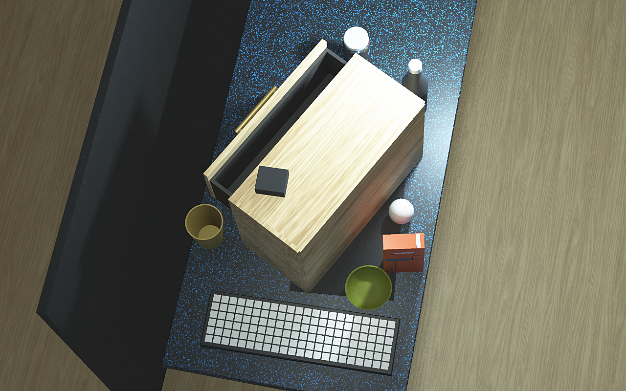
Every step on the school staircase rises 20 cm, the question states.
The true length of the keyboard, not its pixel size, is 43 cm.
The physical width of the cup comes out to 10 cm.
